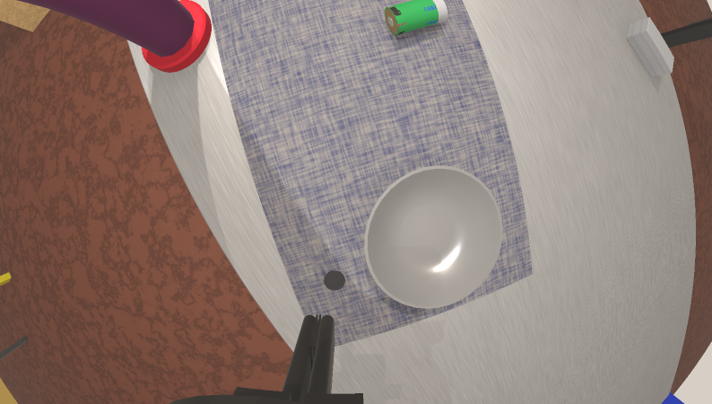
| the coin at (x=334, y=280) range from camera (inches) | 13 |
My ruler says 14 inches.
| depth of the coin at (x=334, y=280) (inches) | 14 |
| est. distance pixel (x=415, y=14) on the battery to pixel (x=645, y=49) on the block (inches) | 19 |
